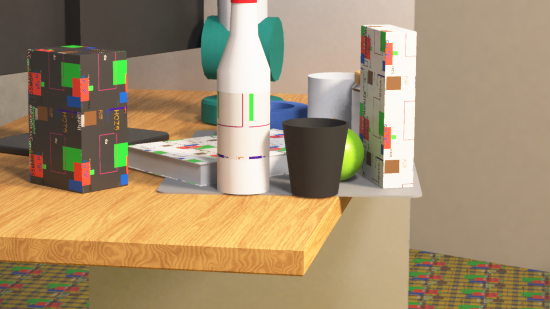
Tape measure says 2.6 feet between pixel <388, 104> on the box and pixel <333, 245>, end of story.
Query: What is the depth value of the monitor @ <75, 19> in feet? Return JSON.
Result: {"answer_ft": 5.5}
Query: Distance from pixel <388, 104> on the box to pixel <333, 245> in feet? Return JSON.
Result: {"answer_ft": 2.6}
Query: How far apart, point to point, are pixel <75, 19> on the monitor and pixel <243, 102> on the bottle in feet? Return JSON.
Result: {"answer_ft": 1.1}
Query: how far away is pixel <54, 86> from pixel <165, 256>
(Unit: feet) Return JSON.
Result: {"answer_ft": 0.9}
